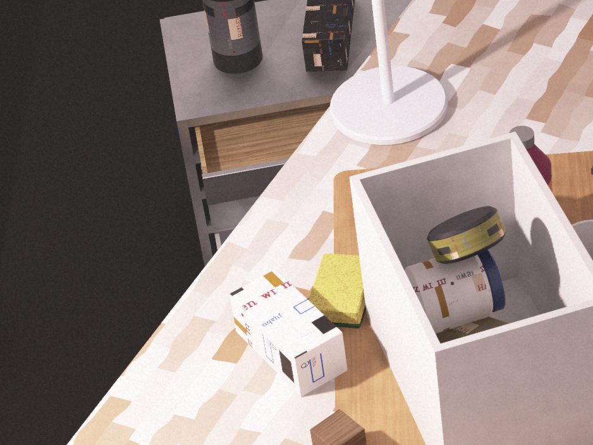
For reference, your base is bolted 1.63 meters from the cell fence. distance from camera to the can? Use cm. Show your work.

Physical size ≈ 8.3 cm
Opposite edges: (432, 249), (501, 220)
Size in pixels = √((501 − 432)² + (249 − 220)²) = 75 px
Focal length ≈ 2080 px
Depth = focal length × physical size ÷ size in pixels = 2080 × 8.3 ÷ 75 = 230.2 cm
